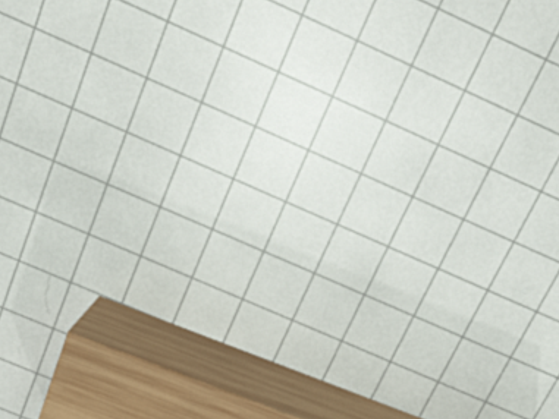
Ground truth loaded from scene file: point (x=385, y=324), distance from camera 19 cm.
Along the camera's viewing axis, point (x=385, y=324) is 19 cm out.
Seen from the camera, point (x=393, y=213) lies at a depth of 18.4 cm.
